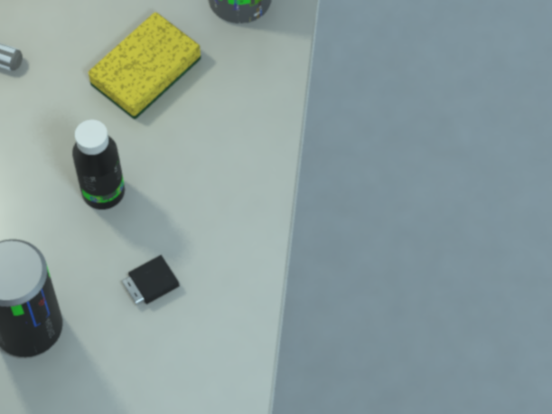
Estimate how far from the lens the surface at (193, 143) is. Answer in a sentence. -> The camera is separated from the surface at (193, 143) by 1.8 metres.
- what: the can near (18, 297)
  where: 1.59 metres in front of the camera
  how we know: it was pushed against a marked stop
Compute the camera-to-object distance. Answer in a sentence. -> The scene depth at the can near (18, 297) is 1.59 metres.
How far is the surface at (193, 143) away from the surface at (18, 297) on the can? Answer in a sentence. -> The straight-line distance between the surface at (18, 297) on the can and the surface at (193, 143) is 0.29 metres.
